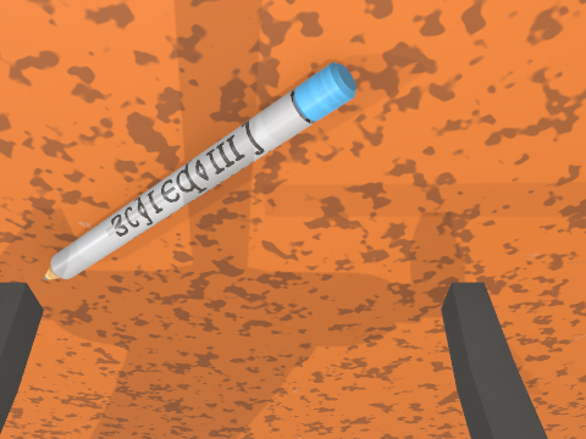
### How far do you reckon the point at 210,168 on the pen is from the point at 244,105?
1.5 cm

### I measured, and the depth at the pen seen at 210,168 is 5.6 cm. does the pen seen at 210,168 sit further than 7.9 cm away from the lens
No

